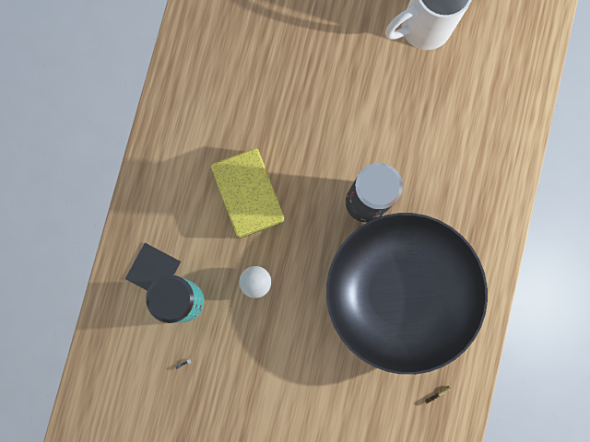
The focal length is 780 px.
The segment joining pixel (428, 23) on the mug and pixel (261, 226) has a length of 319mm.
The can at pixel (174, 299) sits 854mm from the camera.
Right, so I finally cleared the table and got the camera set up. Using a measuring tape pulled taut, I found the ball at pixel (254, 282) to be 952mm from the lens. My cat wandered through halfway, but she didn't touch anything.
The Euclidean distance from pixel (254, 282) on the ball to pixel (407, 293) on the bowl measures 195mm.
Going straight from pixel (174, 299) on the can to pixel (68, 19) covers 1312mm.
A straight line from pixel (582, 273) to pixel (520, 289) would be 154mm long.
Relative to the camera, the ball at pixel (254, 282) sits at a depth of 952mm.
